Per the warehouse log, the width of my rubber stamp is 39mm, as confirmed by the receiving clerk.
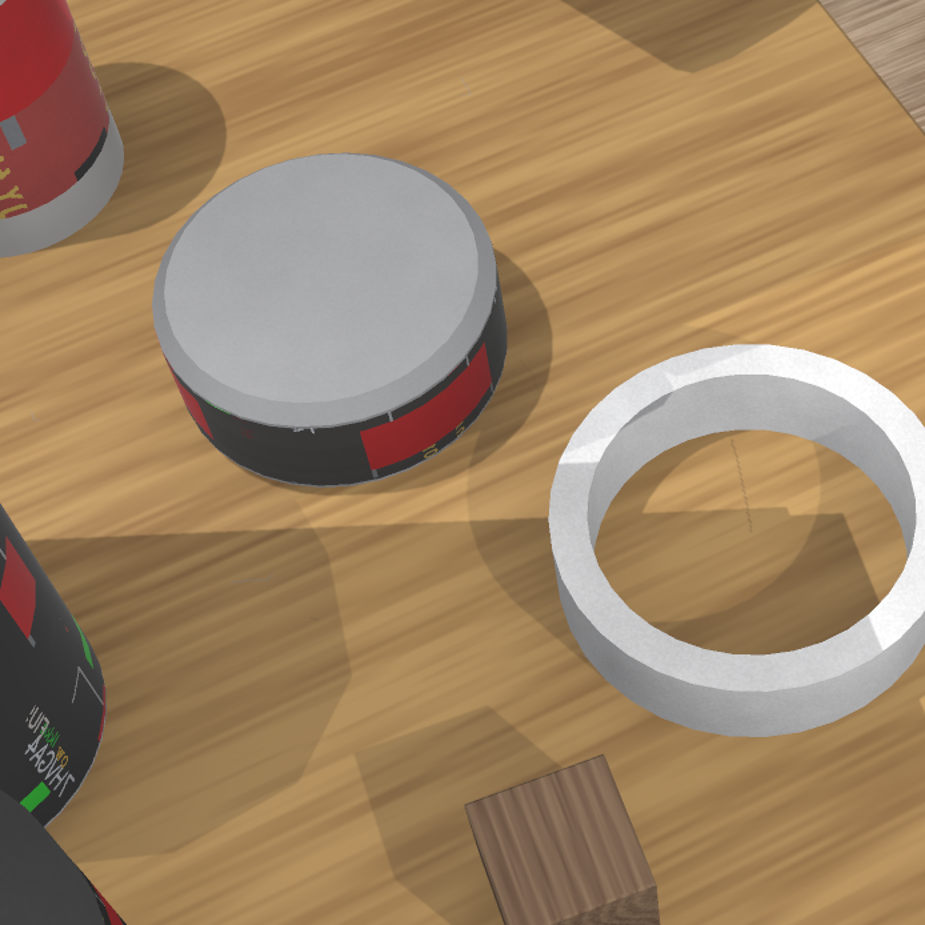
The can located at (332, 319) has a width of 82mm.
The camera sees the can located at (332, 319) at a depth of 449mm.
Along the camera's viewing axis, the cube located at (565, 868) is 381mm out.
